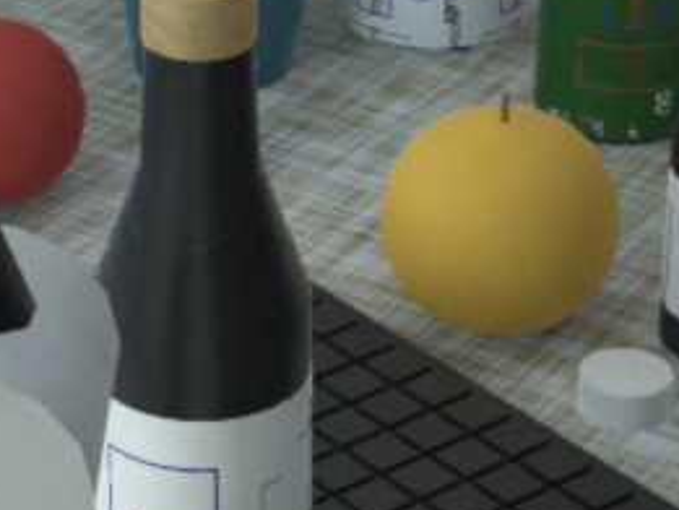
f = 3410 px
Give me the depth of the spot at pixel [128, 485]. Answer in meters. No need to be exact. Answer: 0.92
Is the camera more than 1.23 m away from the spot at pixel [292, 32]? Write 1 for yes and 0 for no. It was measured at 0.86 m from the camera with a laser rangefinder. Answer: 0.
